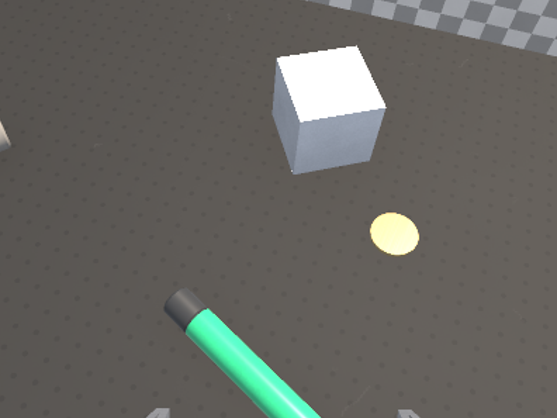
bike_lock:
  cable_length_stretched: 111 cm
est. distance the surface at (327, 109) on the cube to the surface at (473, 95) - 10 cm.
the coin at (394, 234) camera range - 25 cm.
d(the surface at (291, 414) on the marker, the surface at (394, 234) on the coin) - 9 cm.
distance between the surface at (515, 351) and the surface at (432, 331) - 3 cm.
